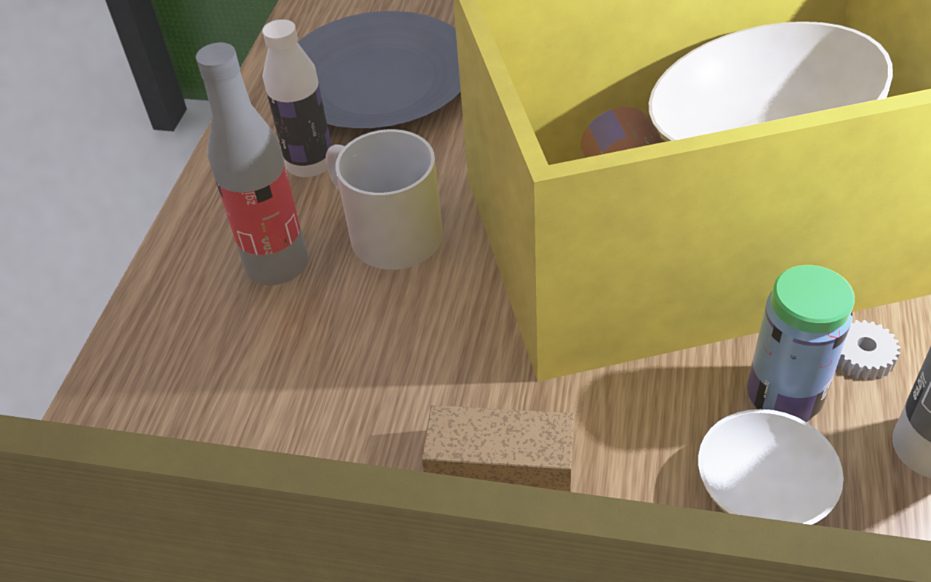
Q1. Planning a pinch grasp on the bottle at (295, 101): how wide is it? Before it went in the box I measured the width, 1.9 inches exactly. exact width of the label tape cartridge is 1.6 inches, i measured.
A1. 1.9 inches

